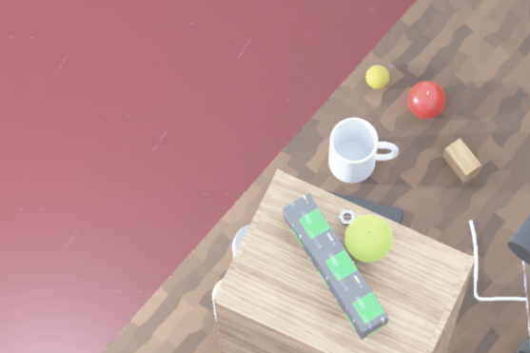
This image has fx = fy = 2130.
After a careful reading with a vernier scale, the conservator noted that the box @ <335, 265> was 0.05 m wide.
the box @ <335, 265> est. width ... 0.05 m.
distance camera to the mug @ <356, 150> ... 3.91 m.
